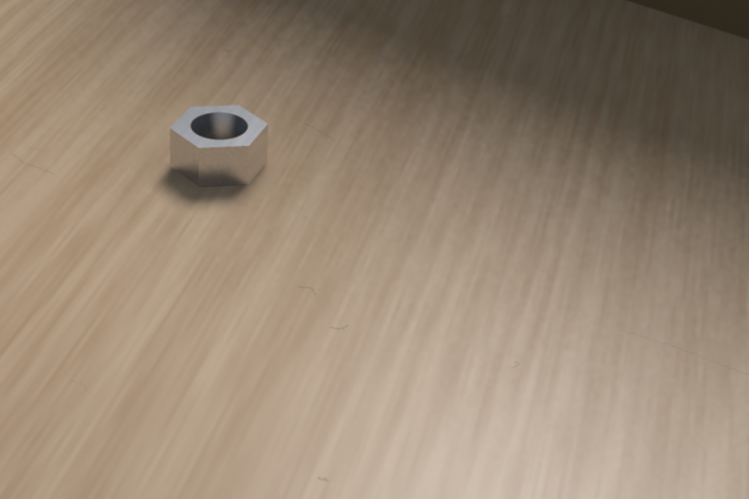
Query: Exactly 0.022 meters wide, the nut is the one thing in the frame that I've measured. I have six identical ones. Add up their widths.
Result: 0.132 meters
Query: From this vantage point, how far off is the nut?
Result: about 0.311 meters
